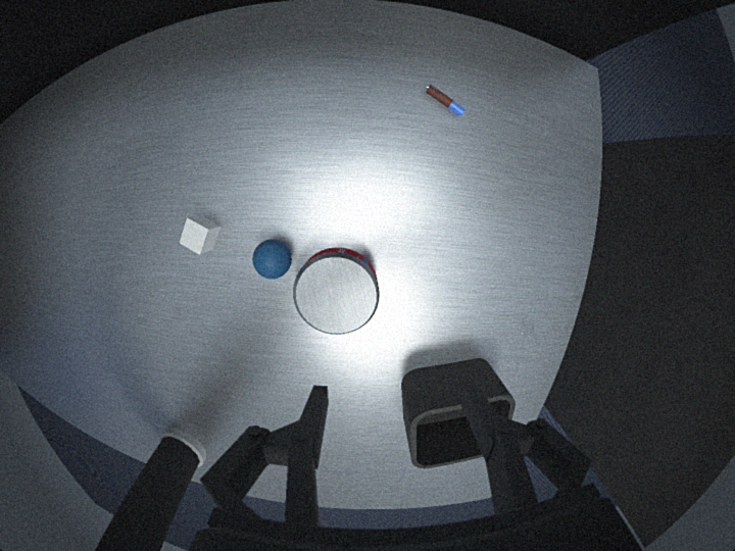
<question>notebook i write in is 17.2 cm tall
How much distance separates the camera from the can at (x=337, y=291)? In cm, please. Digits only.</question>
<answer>26.6</answer>
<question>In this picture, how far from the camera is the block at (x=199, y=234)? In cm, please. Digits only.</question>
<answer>25.3</answer>
